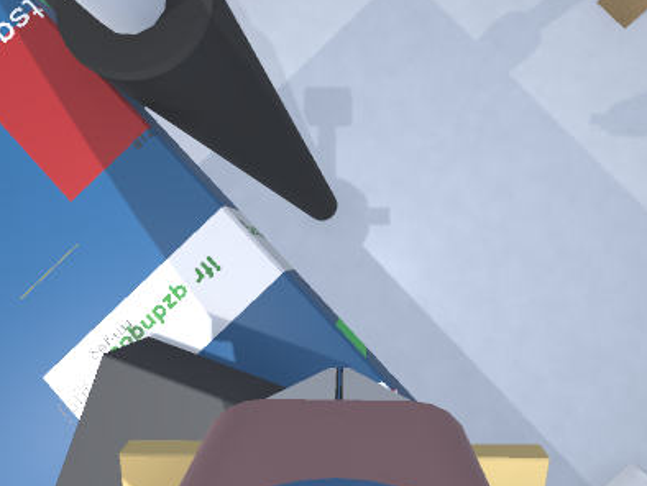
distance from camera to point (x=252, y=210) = 1069 mm.
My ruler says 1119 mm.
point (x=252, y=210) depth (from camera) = 1119 mm.
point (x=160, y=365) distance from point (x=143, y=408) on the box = 21 mm.
